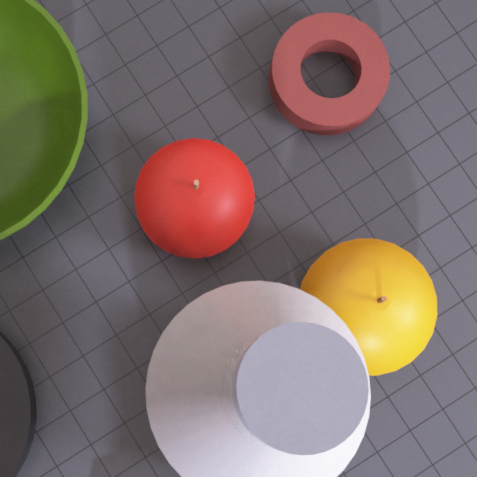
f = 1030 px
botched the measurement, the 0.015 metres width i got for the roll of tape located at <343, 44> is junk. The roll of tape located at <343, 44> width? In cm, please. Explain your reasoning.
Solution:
Distance from the camera ≈ 53.8 cm
Opposite edges: (278, 42), (377, 104)
Size in pixels = √((377 − 278)² + (104 − 42)²) = 117 px
Physical size = distance from the camera × size in pixels ÷ focal length = 53.8 × 117 ÷ 1030 = 6.1 cm
